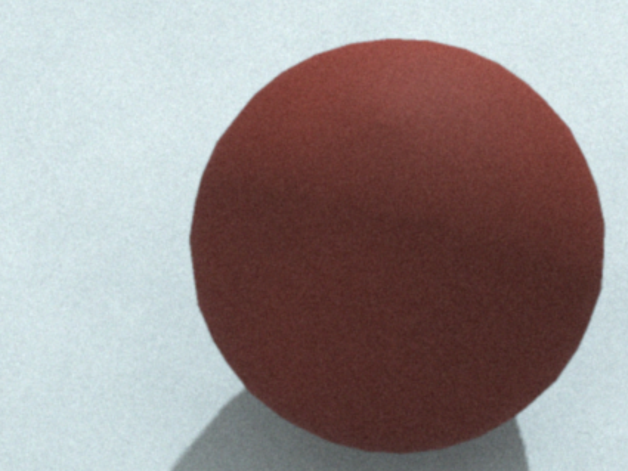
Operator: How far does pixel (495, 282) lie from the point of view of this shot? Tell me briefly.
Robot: The z-distance from the camera to pixel (495, 282) is 48 centimeters.
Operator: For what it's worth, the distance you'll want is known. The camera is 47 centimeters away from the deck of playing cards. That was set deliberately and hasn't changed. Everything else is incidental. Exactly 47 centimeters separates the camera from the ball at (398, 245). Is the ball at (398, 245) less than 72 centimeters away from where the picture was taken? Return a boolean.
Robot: True
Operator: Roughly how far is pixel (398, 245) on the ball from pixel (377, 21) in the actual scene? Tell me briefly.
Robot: The vector from pixel (398, 245) on the ball to pixel (377, 21) has a length of 9 centimeters.
